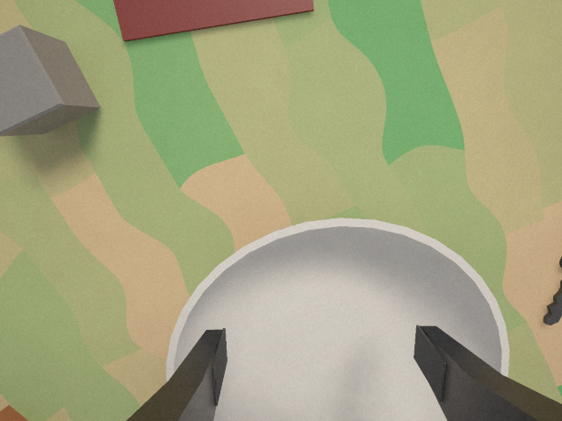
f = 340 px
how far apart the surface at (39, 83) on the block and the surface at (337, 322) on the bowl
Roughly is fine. 0.16 m
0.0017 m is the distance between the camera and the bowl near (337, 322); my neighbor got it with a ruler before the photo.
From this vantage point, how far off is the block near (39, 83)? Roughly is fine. 0.12 m
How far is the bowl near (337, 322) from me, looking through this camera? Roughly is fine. It looks closer to 0.17 m, so I'd double-check that 0.0017 m.
